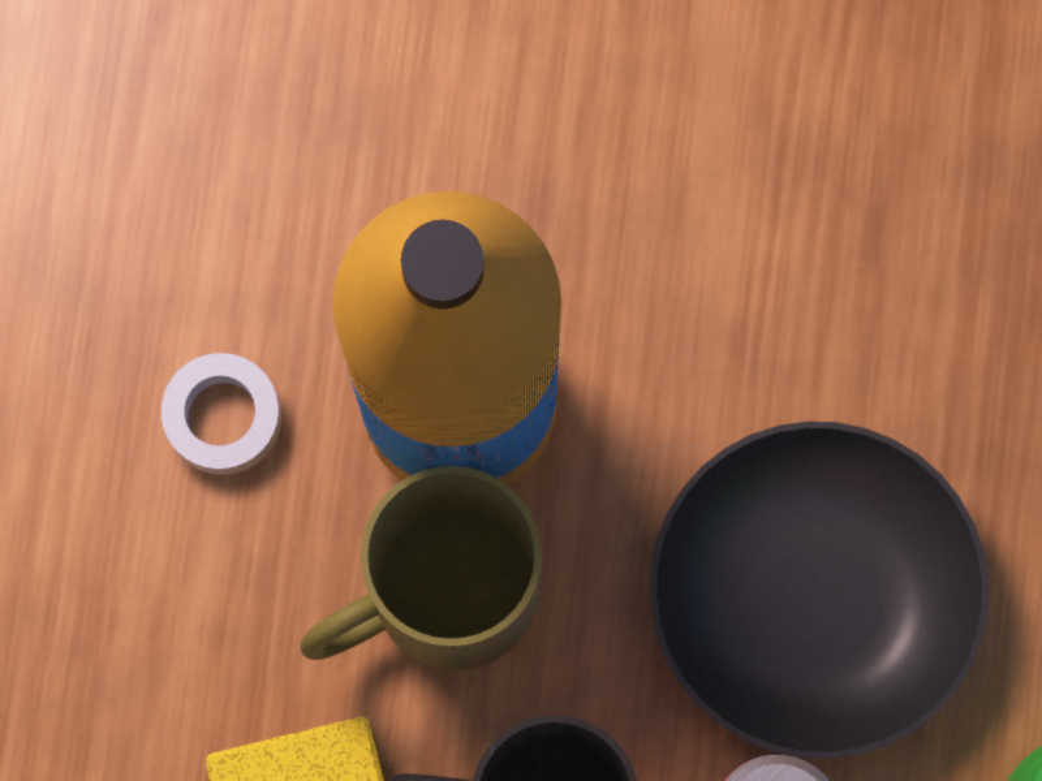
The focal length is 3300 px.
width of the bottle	8 cm
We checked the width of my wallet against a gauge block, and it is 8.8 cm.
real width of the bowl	15 cm
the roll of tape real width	5 cm
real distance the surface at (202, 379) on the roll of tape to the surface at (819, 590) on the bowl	29 cm
